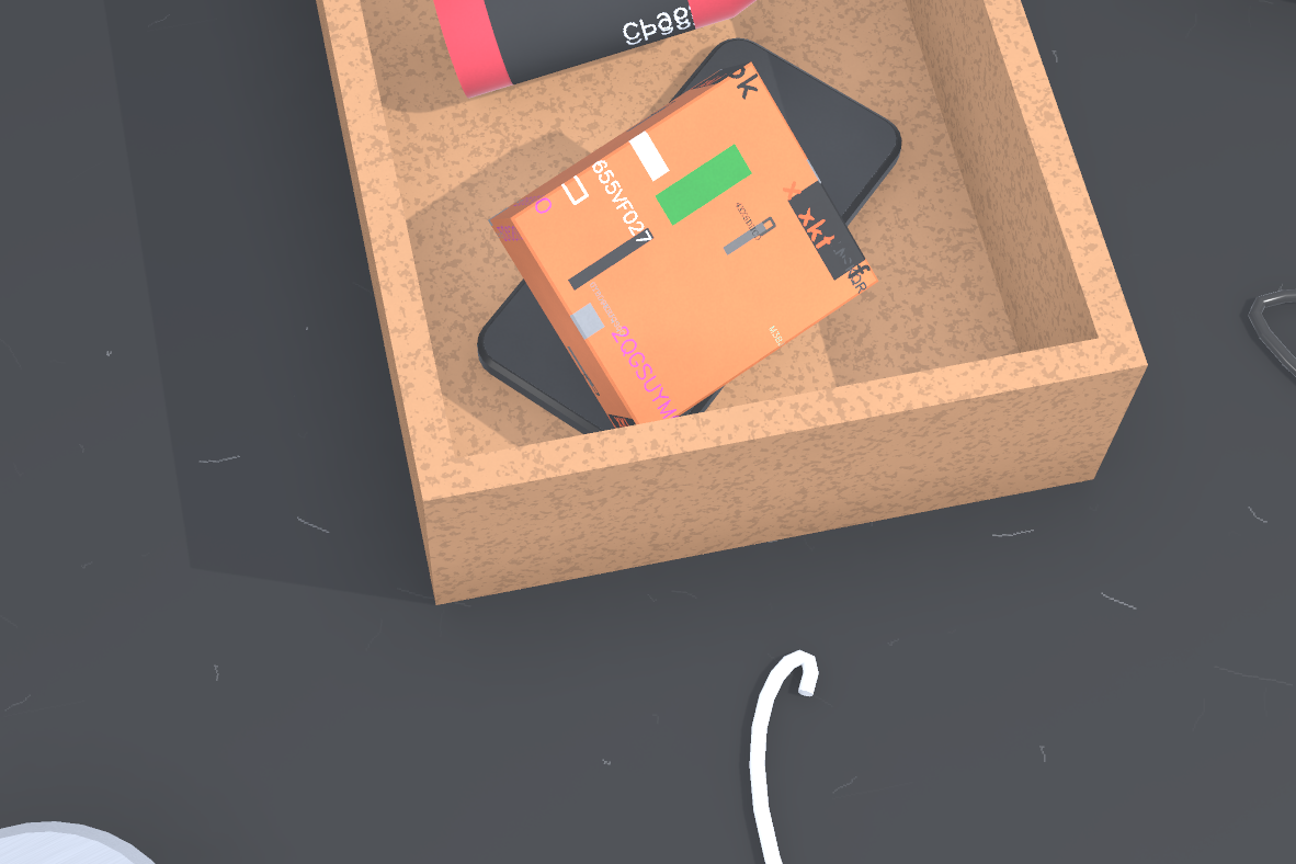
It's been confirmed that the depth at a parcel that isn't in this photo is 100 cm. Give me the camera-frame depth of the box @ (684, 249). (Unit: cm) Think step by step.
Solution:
Real size ~ 8.8 cm
Edges: (558, 334), (813, 169)
Size in the image = sqrt((813 - 558)**2 + (334 - 169)**2) = 304 px
Focal length ~ 2450 px
Distance = focal length * real size / size in the image = 2450 * 8.8 / 304 = 70.9 cm
